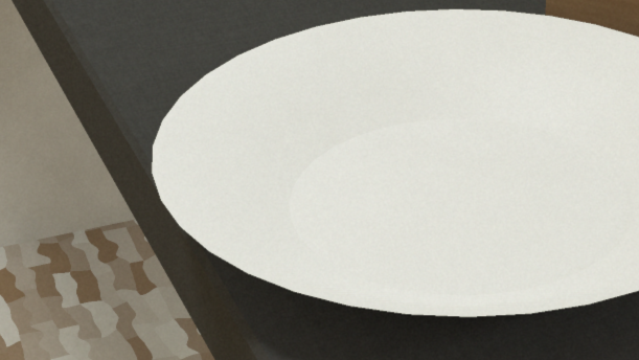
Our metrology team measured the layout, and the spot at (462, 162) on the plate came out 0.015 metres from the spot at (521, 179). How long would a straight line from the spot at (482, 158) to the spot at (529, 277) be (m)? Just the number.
0.051
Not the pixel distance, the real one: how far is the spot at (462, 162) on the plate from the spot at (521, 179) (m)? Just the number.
0.015
